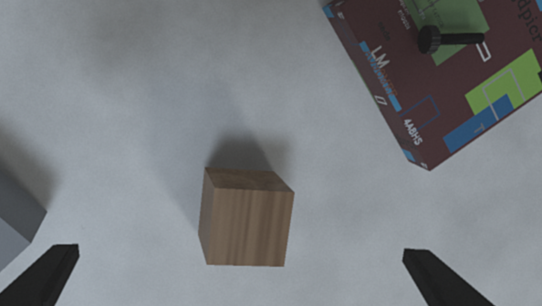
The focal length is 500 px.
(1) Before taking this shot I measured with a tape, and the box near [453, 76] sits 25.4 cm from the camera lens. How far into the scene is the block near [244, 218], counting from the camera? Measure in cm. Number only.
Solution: 22.8
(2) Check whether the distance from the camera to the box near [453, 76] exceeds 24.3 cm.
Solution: Yes
